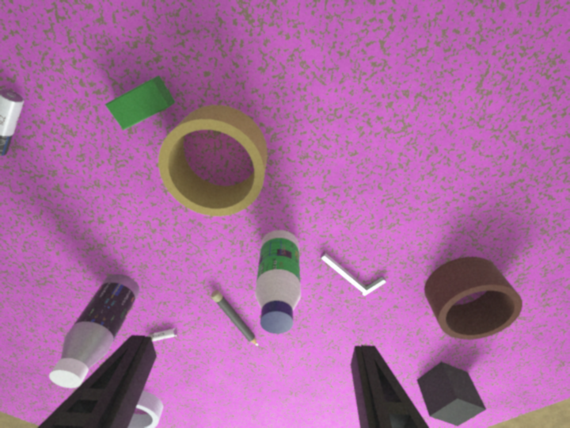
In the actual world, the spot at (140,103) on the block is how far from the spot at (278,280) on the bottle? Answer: Around 20.1 cm.
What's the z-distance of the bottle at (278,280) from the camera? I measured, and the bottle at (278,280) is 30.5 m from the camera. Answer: It looks closer to 30.5 cm, so I'd double-check that 30.5 m.
